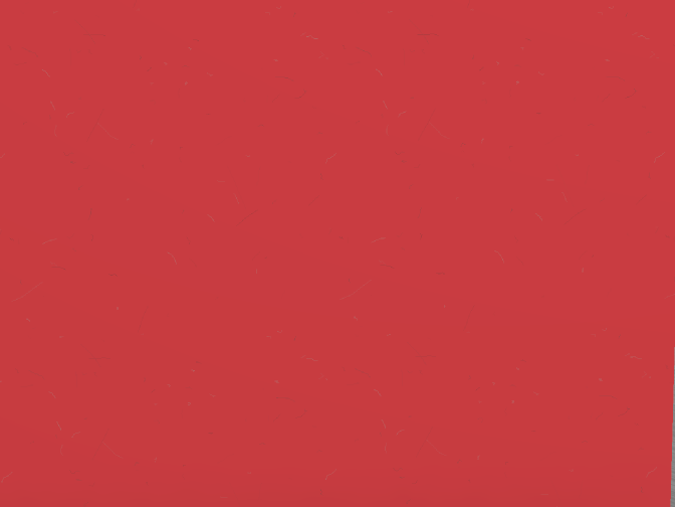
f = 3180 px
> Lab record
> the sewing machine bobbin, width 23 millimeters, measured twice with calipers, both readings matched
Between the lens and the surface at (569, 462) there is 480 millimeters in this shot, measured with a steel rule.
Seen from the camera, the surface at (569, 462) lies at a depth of 480 millimeters.
